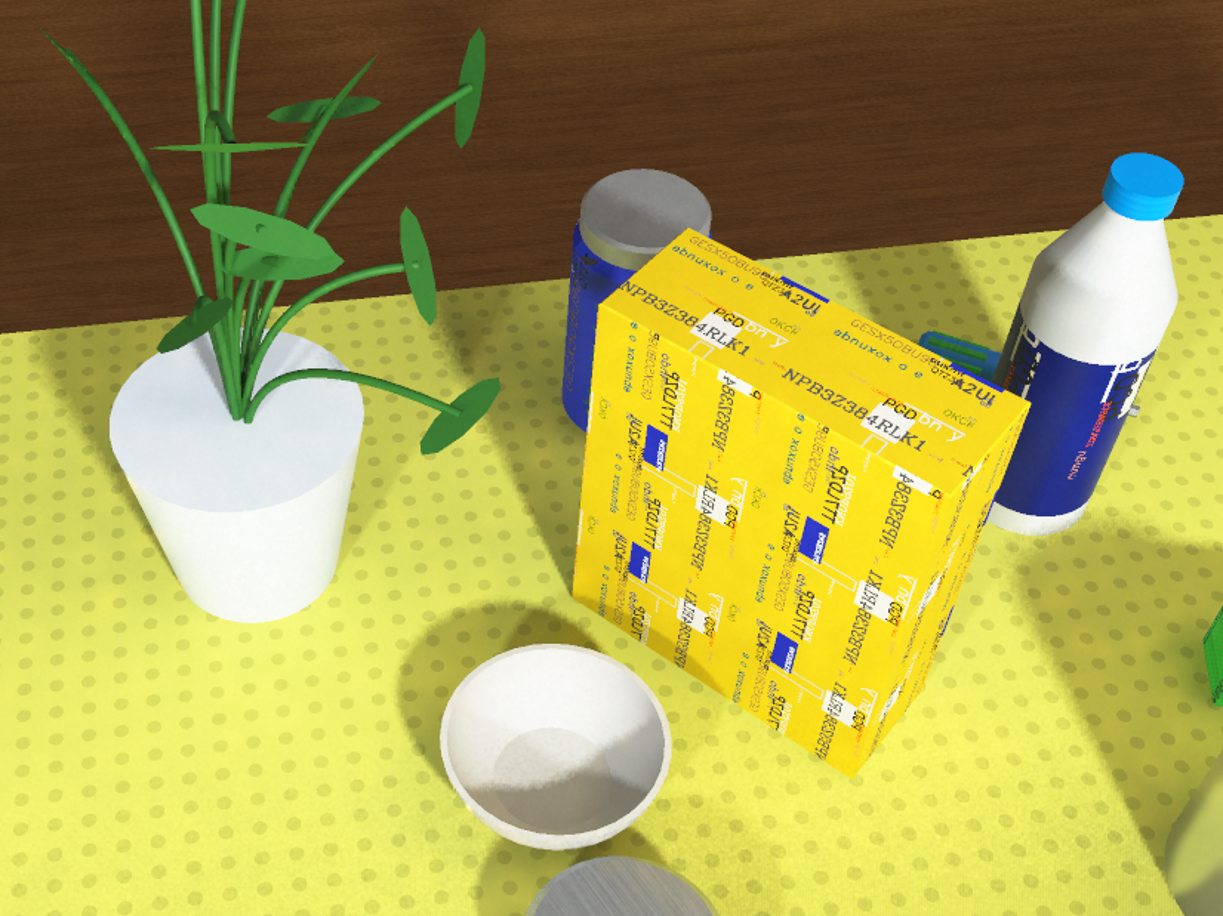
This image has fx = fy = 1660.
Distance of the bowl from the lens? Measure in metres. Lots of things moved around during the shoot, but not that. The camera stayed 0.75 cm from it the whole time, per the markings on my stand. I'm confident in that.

It looks closer to 0.749 m, so I'd double-check that 0.75 cm.

